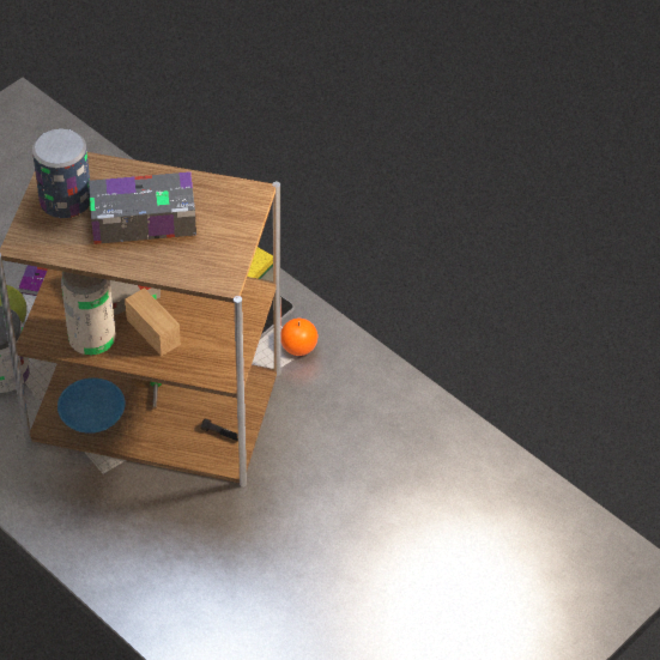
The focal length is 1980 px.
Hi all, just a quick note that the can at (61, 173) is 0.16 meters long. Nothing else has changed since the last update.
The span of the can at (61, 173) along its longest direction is 0.16 meters.
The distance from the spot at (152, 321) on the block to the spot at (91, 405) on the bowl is 0.36 meters.
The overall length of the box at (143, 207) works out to 0.18 meters.
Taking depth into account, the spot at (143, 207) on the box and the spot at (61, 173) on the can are 0.15 meters apart.
